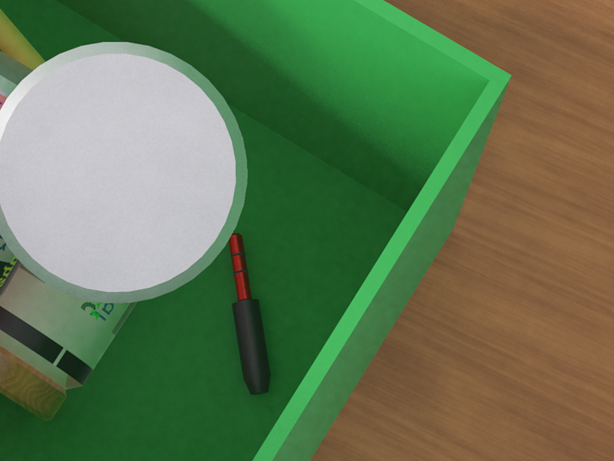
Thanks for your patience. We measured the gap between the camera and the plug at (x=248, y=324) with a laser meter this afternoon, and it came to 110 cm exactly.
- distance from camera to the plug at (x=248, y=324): 110 cm
